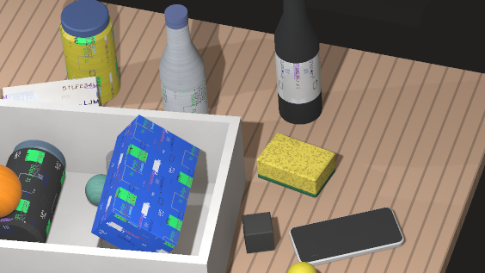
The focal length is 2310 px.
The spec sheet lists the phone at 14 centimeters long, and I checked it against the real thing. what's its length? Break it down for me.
Actual span ≈ 14.0 cm (given)
There's nothing to calculate: the length is 14.0 cm.
